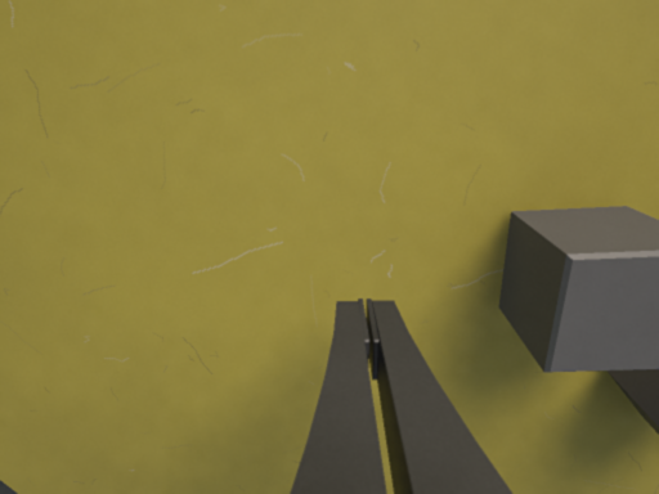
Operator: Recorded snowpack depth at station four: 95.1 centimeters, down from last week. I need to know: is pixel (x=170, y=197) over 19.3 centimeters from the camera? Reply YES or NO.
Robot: NO
